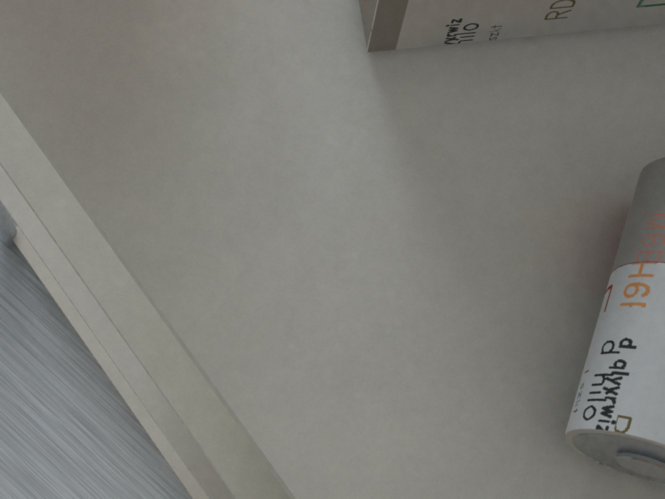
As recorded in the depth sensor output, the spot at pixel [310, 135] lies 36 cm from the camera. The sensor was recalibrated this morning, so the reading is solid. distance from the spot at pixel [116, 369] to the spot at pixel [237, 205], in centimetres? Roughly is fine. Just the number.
55

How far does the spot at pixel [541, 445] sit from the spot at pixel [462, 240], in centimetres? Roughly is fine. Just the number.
6

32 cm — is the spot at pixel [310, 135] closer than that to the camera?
No.

